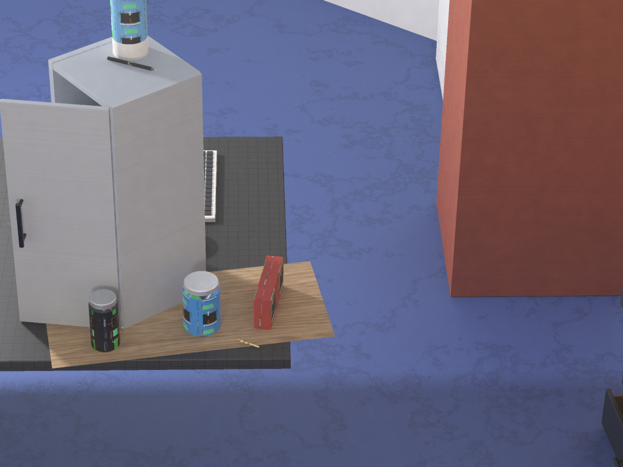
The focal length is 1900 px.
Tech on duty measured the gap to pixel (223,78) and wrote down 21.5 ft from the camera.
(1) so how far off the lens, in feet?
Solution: 21.5 ft
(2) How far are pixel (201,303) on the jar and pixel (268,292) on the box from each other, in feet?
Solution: around 0.5 ft
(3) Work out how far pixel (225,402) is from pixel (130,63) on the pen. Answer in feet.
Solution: around 4.6 ft
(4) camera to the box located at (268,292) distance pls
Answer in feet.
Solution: around 13.9 ft
